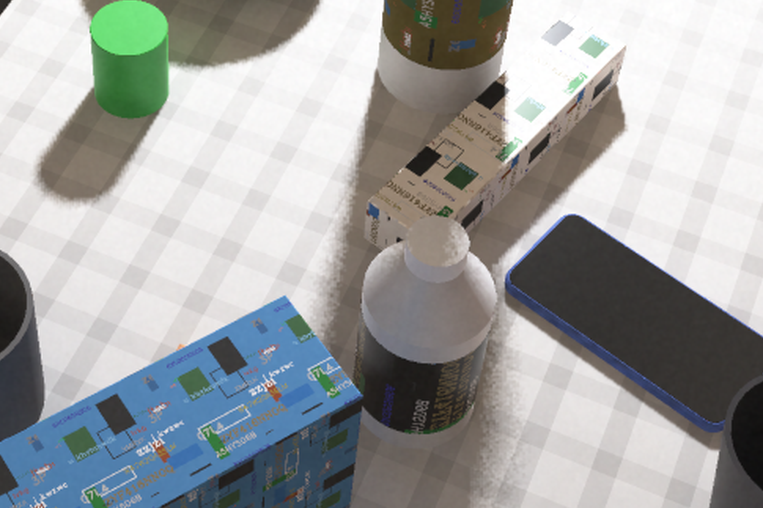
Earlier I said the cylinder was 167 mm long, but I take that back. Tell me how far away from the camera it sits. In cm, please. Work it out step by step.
Real span ≈ 7.0 cm
Edges: (128, 0), (131, 116)
Span in pixels = √((131 - 128)² + (116 - 0)²) = 116 px
Focal length ≈ 1750 px
Distance = focal length · real span / span in pixels = 1750 · 7.0 / 116 = 105.6 cm
